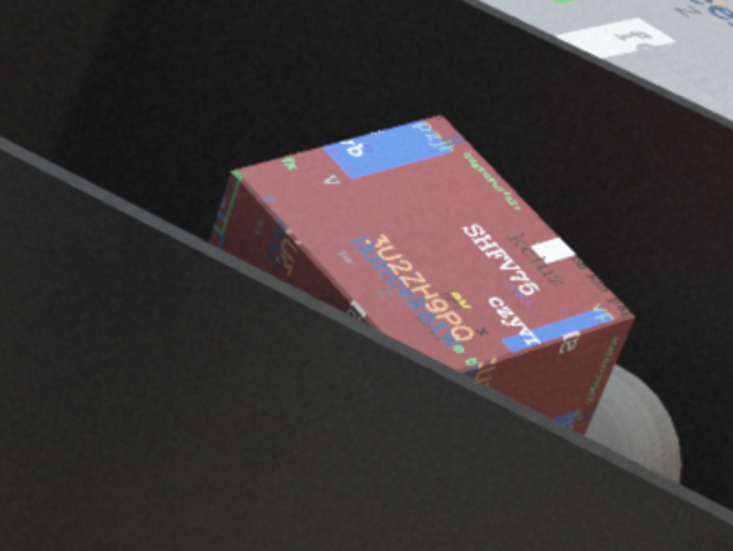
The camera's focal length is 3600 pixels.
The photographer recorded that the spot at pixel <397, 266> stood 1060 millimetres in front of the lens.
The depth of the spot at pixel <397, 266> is 1060 millimetres.
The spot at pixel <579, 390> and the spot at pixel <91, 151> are 289 millimetres apart.
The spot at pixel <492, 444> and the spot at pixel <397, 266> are 84 millimetres apart.
